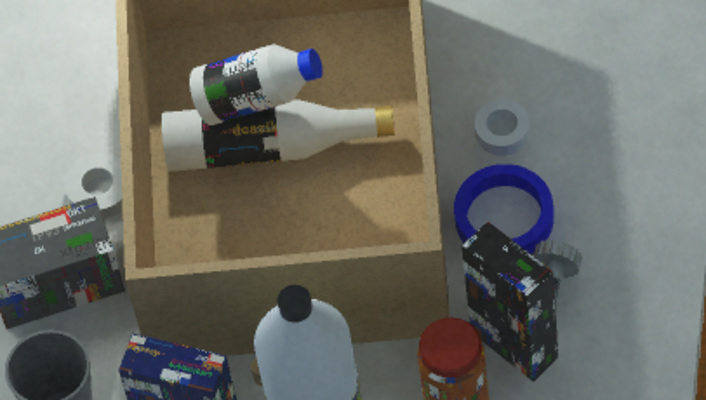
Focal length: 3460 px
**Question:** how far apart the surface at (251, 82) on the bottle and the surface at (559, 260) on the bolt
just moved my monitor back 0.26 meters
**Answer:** 0.35 meters

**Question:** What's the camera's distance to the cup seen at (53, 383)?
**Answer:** 3.39 meters

